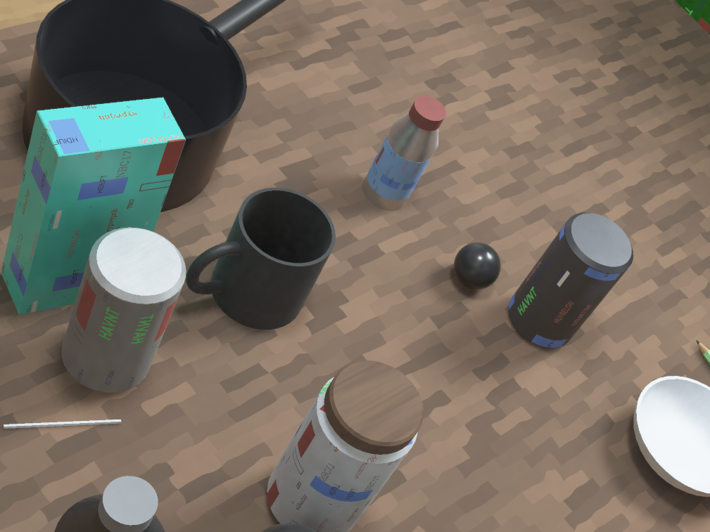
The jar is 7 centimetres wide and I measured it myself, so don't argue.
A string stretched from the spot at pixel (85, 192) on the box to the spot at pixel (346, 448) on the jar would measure 25 centimetres.
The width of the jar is 7 centimetres.
